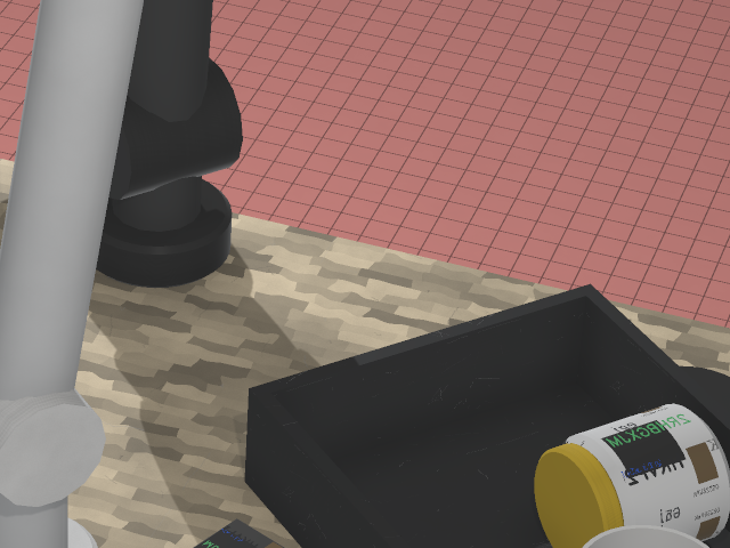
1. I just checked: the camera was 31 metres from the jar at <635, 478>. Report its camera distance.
Roughly 1.99 metres. The 31 metres figure must have the wrong number or unit.
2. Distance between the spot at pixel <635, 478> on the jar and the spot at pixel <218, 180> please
My estimate is 1.98 metres.
